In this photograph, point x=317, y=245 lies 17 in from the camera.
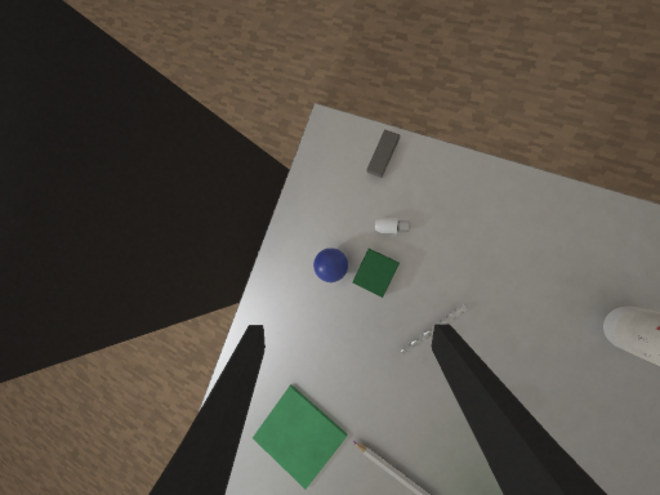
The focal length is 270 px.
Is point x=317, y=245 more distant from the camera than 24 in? No.
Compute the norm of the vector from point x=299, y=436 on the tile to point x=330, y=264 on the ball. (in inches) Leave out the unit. 11
